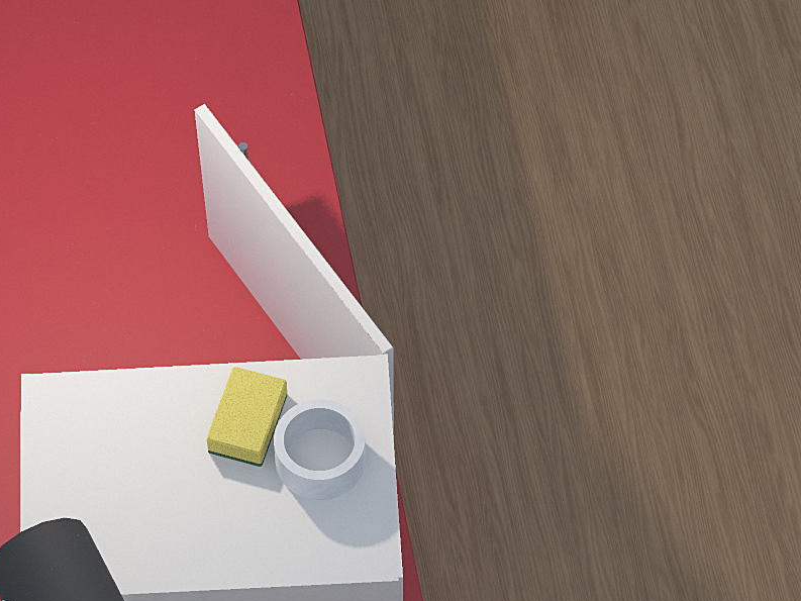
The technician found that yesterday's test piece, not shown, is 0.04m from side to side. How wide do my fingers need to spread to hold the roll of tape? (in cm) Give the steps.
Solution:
Distance from the camera ≈ 300.4 cm
Edge pixels: (275, 449), (365, 449)
Apparent size = 365 - 275 = 90 px
Focal length ≈ 2830 px
True size = distance from the camera × apparent size / focal length = 300.4 × 90 / 2830 = 9.6 cm
